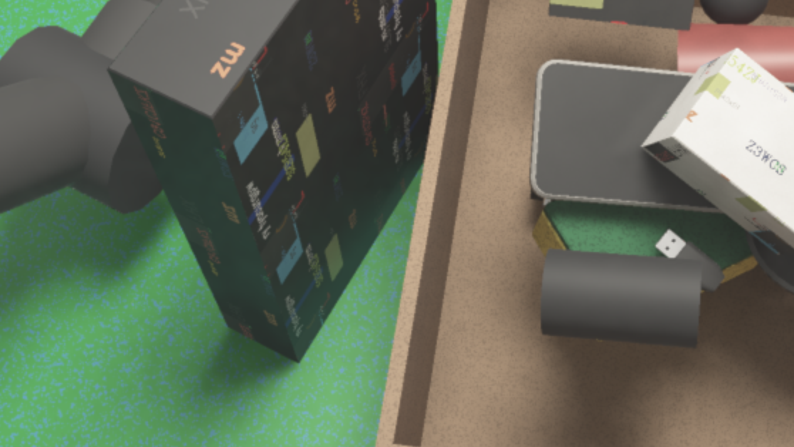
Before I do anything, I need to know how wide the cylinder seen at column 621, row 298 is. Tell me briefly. Maybe 42 mm.
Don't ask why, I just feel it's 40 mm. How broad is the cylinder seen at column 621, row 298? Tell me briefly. The cylinder seen at column 621, row 298: about 42 mm.
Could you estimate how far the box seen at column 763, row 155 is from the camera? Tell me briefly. 596 mm, roughly.
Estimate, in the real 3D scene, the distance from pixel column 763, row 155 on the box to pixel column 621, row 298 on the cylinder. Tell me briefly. Close to 98 mm.
